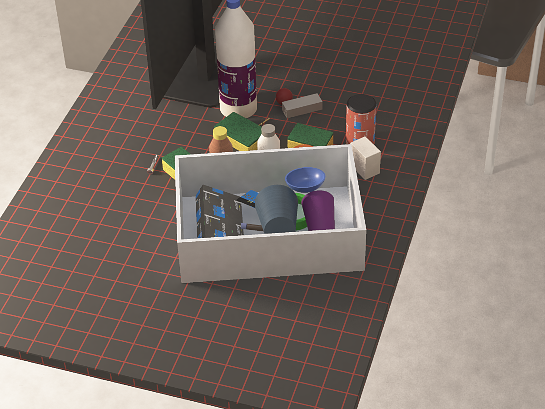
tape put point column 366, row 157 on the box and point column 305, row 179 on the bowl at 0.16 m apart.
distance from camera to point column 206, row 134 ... 3.06 m
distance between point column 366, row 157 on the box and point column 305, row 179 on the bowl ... 0.16 m
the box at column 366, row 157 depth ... 2.89 m
